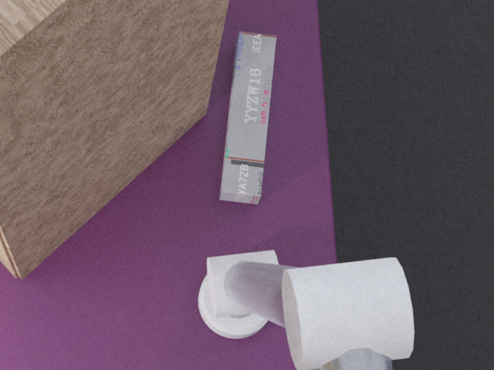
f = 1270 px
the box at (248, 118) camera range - 1.4m
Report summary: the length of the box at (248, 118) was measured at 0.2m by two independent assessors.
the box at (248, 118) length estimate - 0.2m
